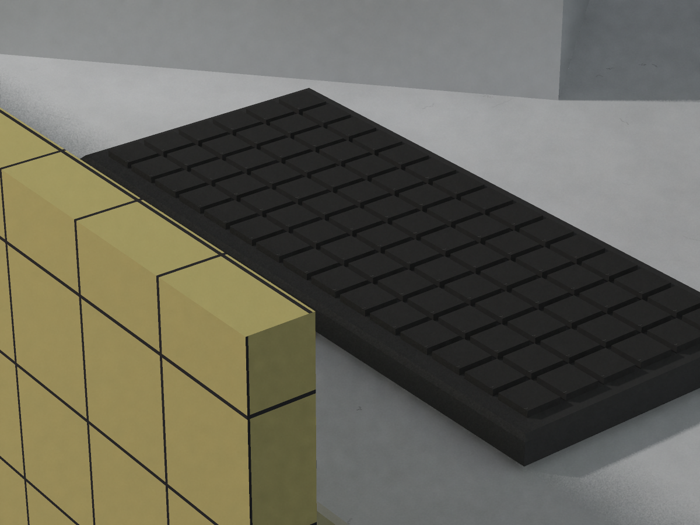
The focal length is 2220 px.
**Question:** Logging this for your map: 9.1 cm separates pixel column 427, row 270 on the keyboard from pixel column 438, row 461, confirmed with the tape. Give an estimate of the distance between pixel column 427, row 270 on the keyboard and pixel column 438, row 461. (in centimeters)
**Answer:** 9.1 cm.

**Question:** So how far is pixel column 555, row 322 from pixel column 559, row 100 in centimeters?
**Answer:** Approximately 19.9 cm.

